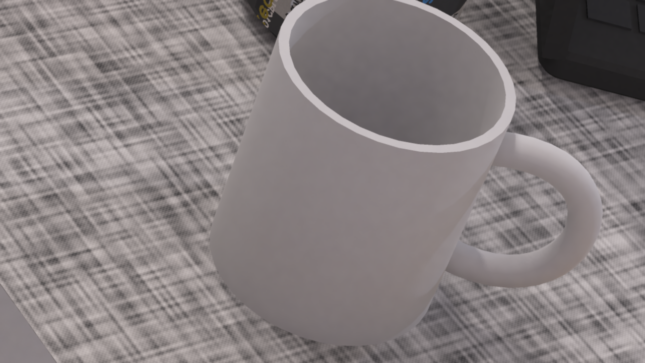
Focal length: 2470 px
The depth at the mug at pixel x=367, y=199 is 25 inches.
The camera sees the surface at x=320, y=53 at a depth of 27 inches.
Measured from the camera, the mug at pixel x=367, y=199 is 25 inches away.
